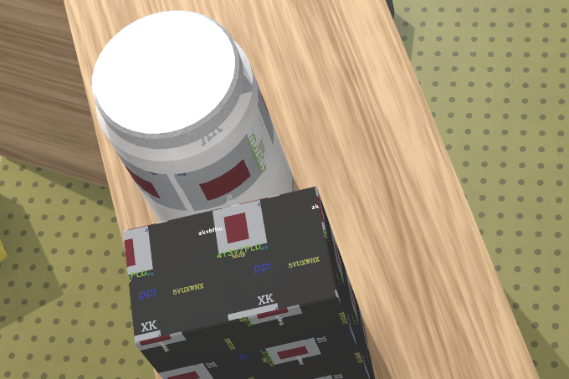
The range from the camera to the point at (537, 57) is 140 cm.
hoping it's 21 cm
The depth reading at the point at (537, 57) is 140 cm.
